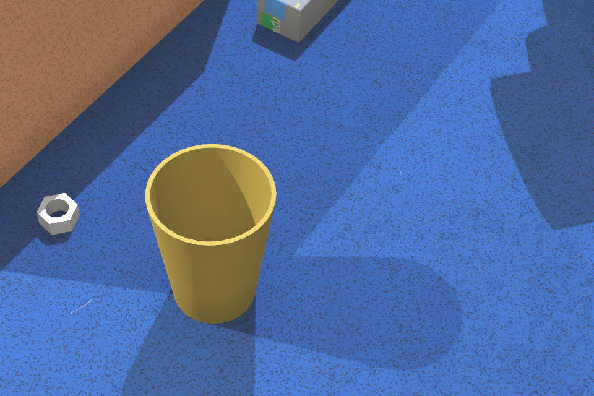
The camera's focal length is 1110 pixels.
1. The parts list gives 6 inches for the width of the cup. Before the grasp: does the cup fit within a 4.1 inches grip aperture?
No.
